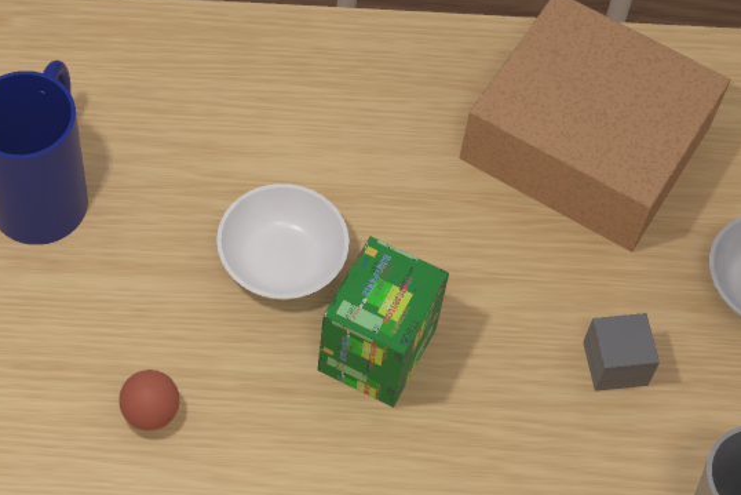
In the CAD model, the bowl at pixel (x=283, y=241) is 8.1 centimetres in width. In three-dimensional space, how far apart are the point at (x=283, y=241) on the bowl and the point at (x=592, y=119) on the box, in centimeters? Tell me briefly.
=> 21 centimetres
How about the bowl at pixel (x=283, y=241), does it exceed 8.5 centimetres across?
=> nope
